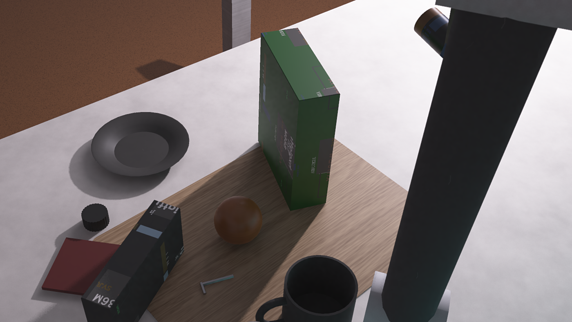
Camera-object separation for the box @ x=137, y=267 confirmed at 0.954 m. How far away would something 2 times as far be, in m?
1.908 m

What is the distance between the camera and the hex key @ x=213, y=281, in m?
1.07 m

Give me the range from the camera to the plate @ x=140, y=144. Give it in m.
1.304 m

